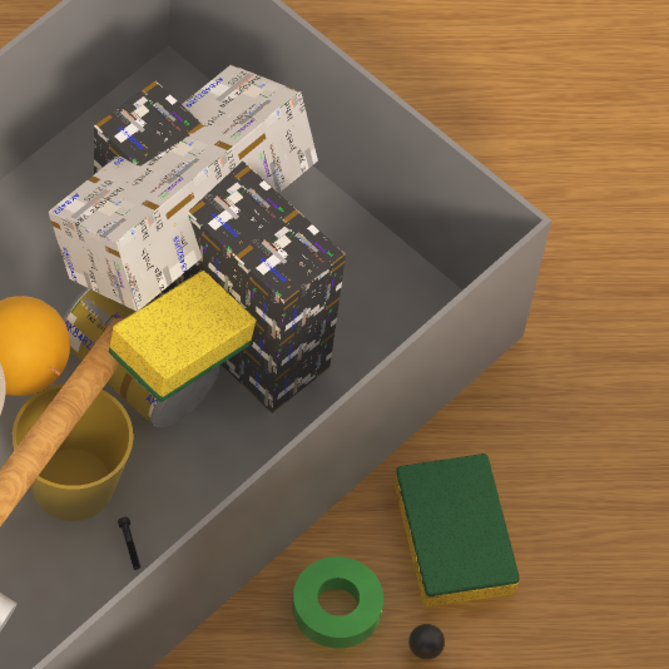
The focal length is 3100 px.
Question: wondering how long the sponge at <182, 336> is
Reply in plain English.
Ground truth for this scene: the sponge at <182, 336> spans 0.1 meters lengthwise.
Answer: The true length of the sponge at <182, 336>, not its pixel size, is 0.1 meters.

